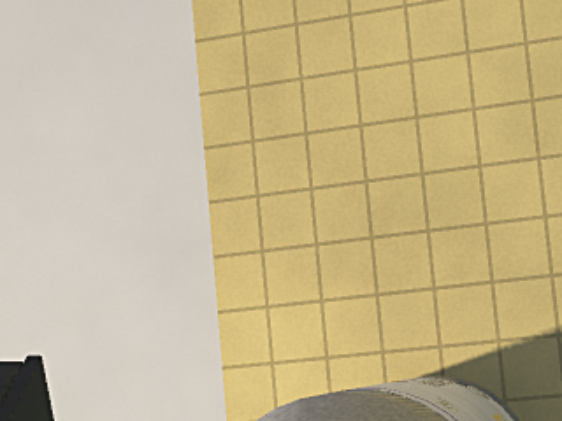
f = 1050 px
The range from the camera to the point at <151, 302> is 32.1 centimeters.
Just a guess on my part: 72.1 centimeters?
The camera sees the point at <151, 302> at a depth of 32.1 centimeters.
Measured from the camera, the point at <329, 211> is 30.6 centimeters away.
